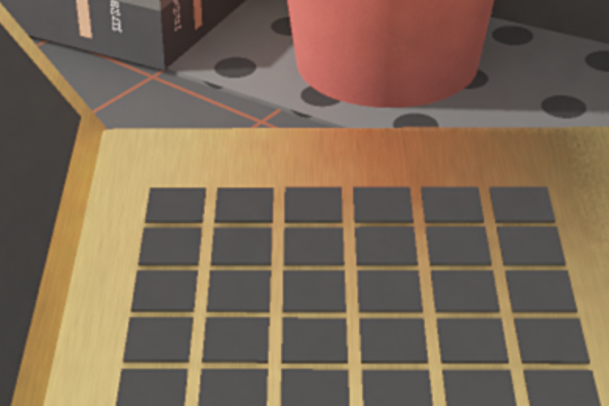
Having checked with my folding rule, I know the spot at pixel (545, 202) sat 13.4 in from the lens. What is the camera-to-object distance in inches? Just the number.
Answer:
13.4
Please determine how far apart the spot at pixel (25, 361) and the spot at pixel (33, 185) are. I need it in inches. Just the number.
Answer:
2.1
